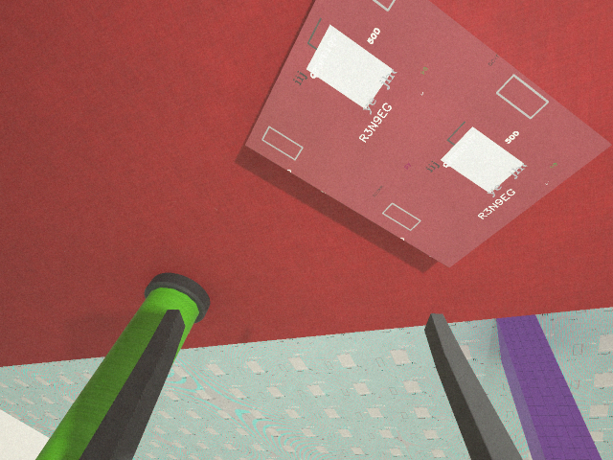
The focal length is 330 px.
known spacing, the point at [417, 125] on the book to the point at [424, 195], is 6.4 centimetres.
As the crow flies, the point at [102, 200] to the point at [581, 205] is 50.4 centimetres.
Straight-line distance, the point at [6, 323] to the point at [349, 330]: 65.6 centimetres.
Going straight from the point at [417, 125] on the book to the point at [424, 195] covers 6.4 centimetres.
